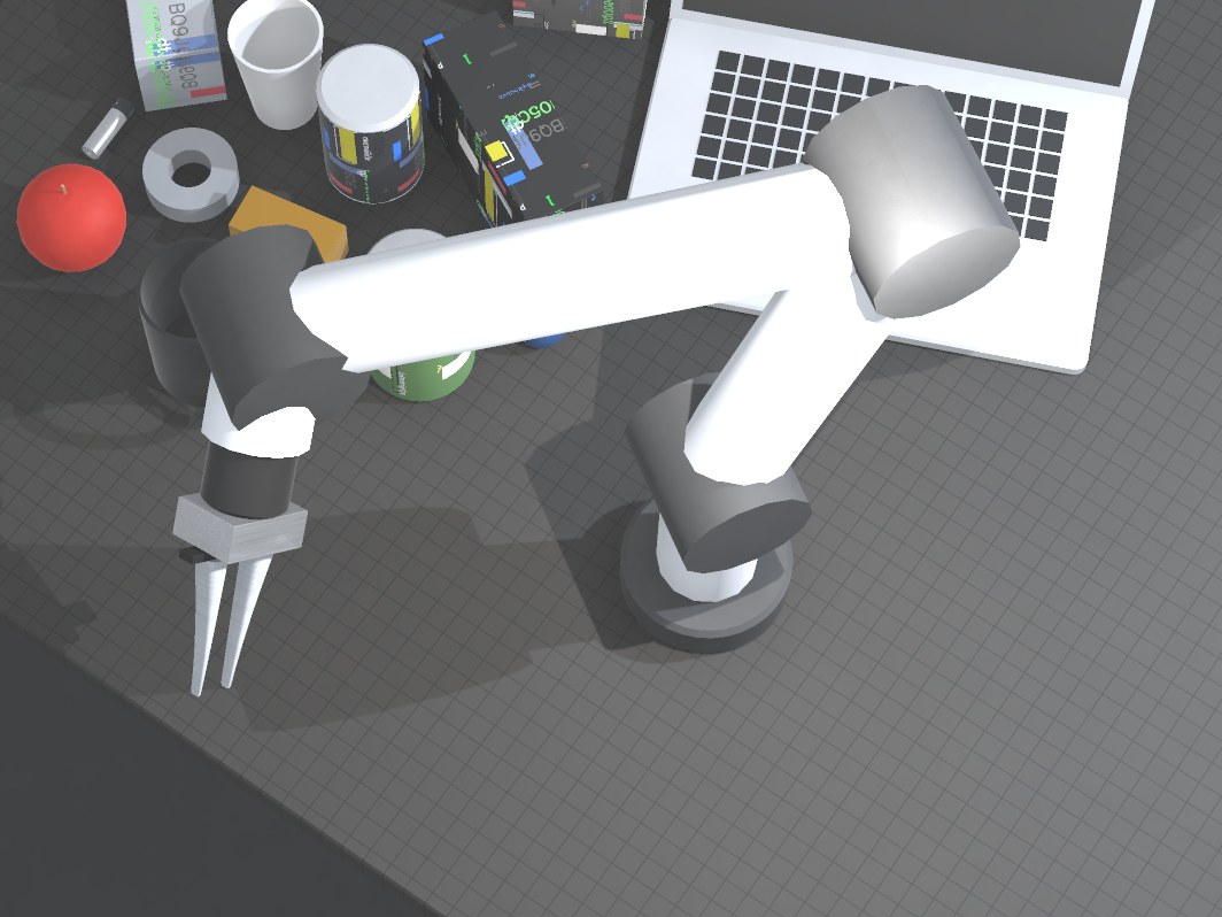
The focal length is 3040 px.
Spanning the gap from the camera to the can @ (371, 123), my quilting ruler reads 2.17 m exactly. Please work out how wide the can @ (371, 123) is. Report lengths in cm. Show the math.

Distance = 217.0 cm (given)
Opposite edges: (320, 127), (421, 120)
Apparent size = √((421 - 320)² + (127 - 120)²) = 101 px
Physical size = distance · apparent size / focal length = 217.0 · 101 / 3040 = 7.2 cm
